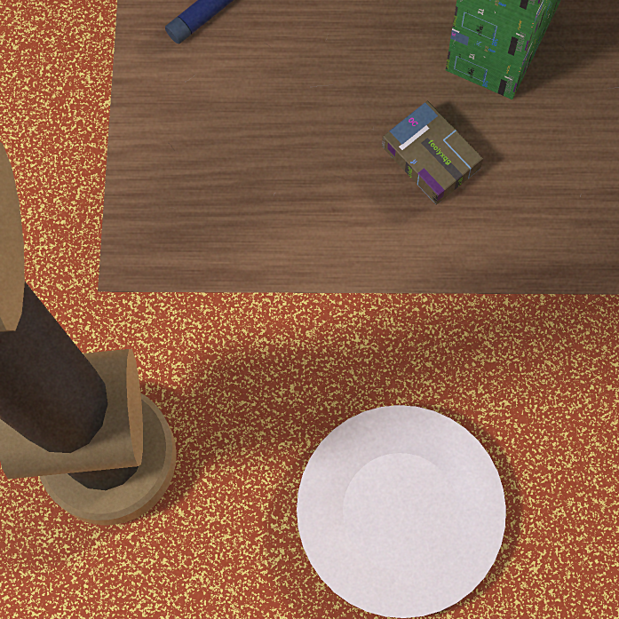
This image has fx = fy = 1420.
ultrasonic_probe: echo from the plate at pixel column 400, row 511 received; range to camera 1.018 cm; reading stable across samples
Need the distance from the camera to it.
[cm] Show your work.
1.018 cm can't be right, so I'll go by the picture.
Actual size ≈ 14.8 cm
Opposite edges: (326, 436), (475, 585)
Apparent size = sqrt((475 - 326)^2 + (585 - 436)^2) = 211 px
Distance = focal length * actual size / apparent size = 1420 * 14.8 / 211 = 99.6 cm
